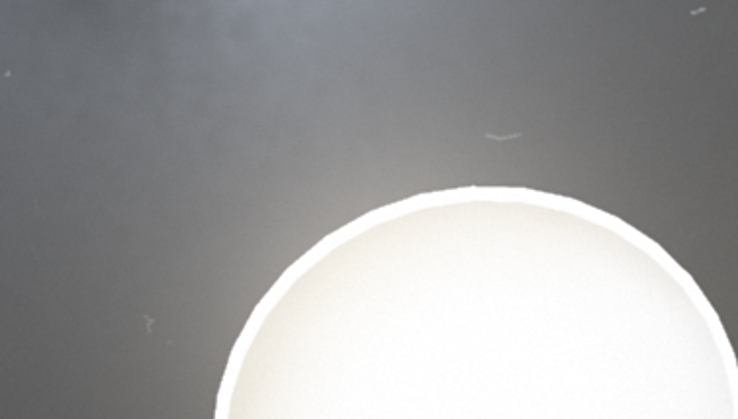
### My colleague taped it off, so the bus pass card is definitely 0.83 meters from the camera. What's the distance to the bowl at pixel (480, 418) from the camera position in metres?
0.234 meters

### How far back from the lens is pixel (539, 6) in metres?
0.231 meters

